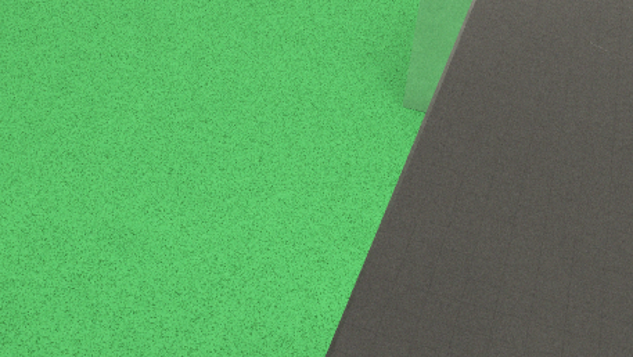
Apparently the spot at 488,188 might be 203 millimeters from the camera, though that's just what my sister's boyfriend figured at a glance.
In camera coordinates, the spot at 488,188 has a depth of 280 millimeters.
